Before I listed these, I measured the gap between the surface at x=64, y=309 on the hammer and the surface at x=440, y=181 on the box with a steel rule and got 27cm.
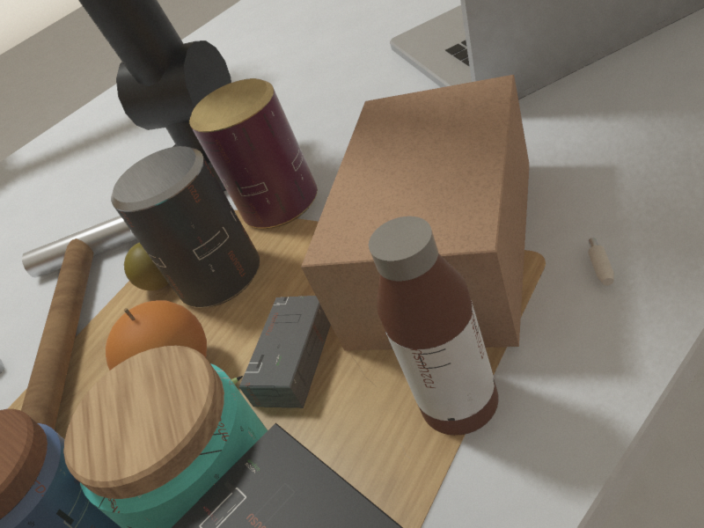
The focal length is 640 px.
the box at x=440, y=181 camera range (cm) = 31.8
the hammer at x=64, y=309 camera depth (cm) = 43
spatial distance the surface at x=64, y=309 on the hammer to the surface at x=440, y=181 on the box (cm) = 27
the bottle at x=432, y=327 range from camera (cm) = 24.1
